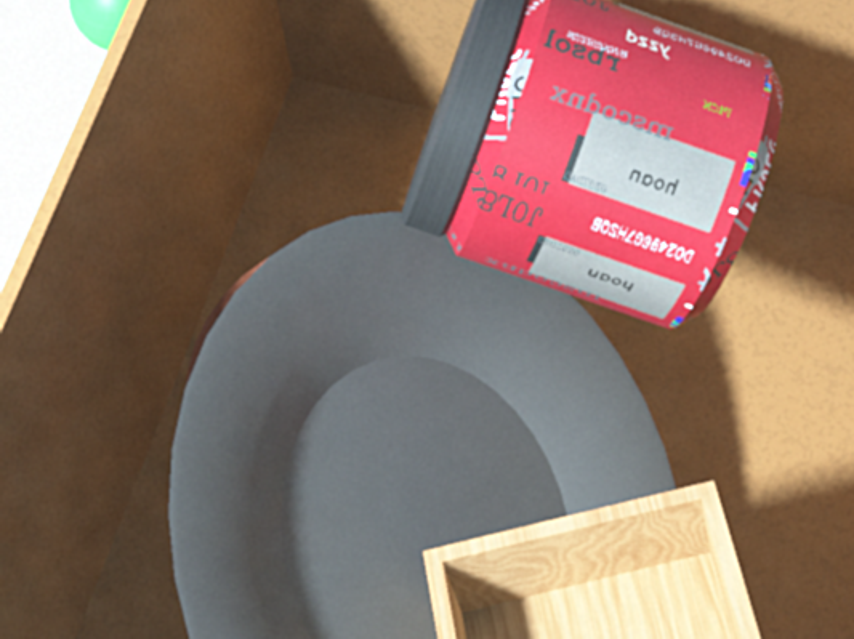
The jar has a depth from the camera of 526 millimetres.
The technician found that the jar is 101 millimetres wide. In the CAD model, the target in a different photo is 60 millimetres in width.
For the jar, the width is 101 millimetres.
